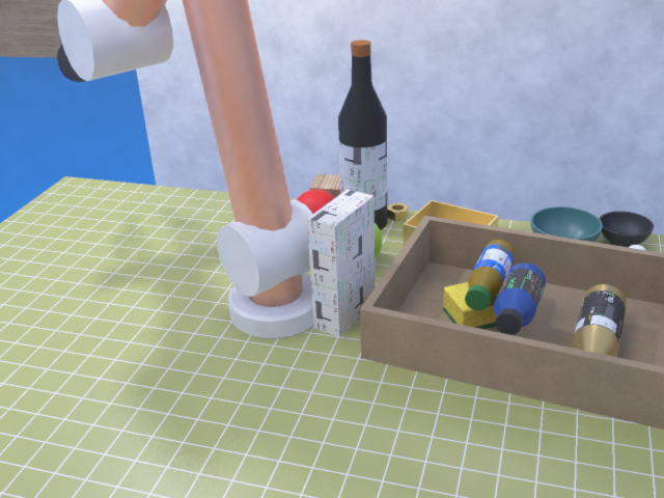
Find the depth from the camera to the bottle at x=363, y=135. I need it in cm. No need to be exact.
approx. 116 cm

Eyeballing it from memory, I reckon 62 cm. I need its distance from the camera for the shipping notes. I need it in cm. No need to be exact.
approx. 116 cm

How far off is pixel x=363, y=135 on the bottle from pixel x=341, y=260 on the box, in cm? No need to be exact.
approx. 28 cm

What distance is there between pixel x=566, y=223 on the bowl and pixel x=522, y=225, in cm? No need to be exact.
approx. 7 cm

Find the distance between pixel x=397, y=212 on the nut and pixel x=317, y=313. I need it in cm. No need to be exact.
approx. 33 cm

